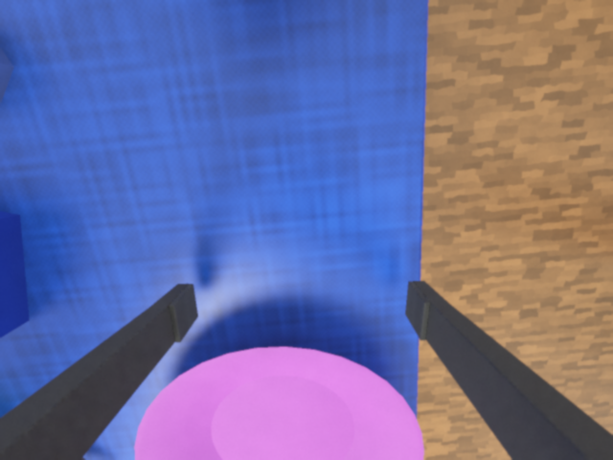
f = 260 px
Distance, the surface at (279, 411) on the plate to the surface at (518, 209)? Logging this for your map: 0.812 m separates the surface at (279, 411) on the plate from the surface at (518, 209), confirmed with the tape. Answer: 0.812 m
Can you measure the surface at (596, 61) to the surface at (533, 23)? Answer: 0.176 m
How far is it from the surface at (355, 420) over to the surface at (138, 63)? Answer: 0.169 m
